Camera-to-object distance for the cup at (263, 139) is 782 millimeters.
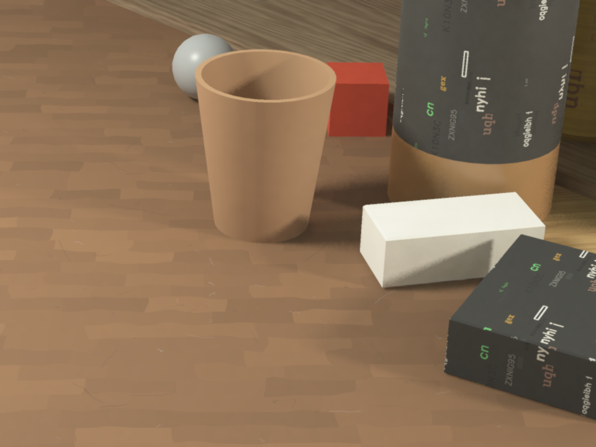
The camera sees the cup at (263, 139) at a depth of 782 millimeters.
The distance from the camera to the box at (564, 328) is 690 millimeters.
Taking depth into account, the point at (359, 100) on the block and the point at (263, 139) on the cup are 178 millimeters apart.
